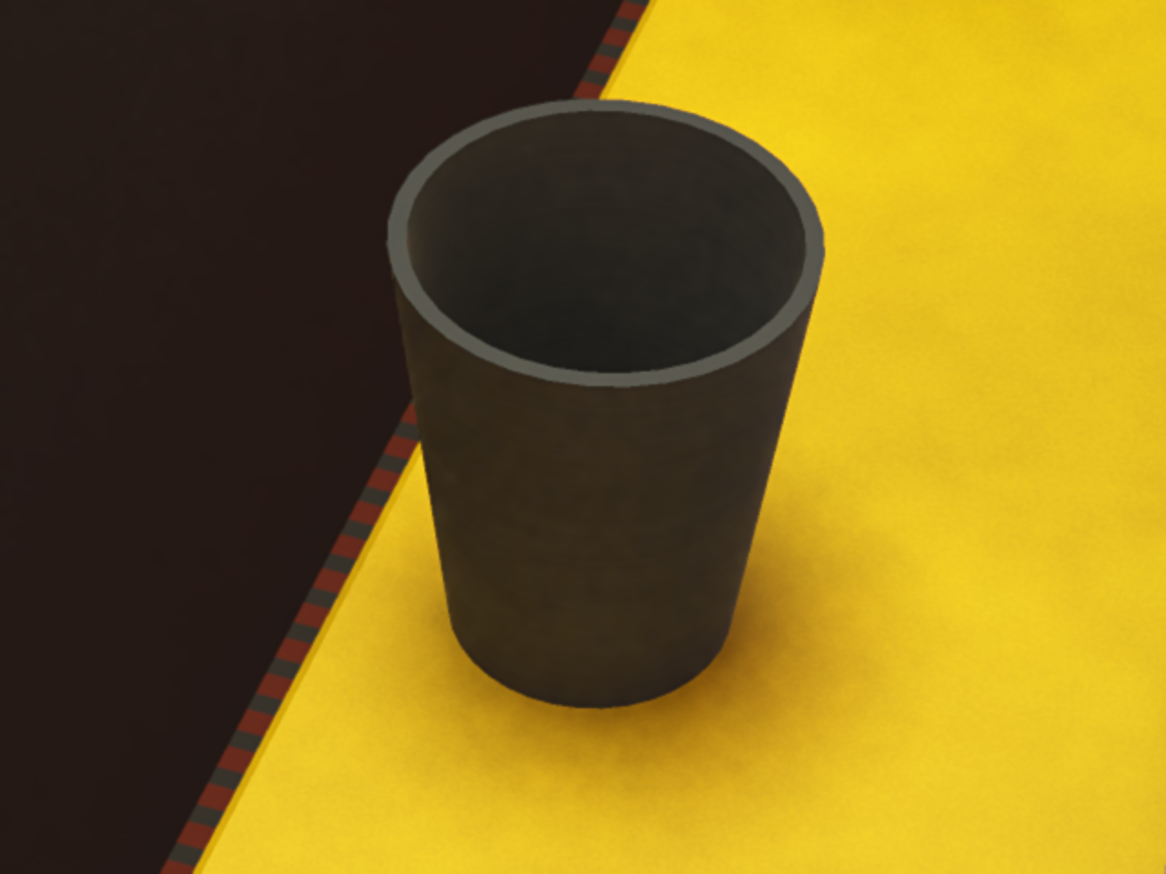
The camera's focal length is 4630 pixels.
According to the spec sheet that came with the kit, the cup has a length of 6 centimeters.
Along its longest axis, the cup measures 6 centimeters.
